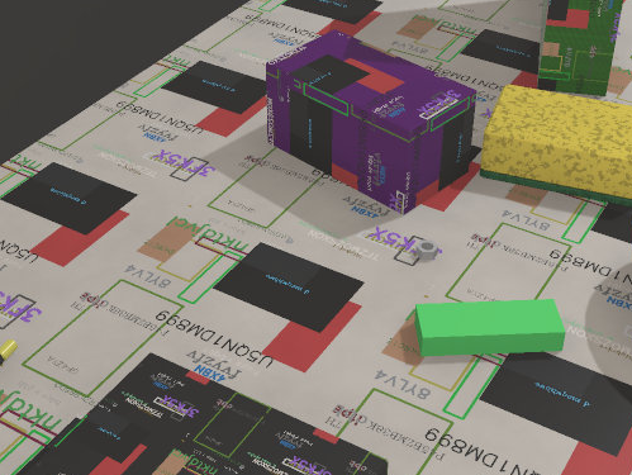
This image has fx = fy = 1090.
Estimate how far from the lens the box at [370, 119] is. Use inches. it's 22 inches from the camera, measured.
22
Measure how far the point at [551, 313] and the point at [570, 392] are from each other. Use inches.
1.6
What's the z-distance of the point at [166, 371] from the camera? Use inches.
18.5
